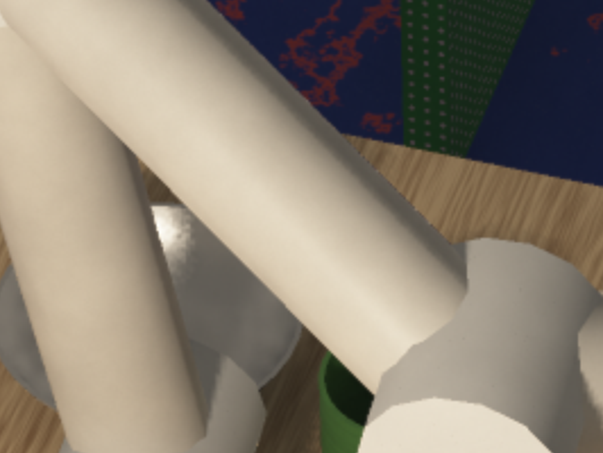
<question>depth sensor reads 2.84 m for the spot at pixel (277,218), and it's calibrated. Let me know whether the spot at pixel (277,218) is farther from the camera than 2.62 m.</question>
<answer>yes</answer>
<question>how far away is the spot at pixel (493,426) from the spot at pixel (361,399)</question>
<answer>~0.58 m</answer>
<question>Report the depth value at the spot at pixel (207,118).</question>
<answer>~2.85 m</answer>
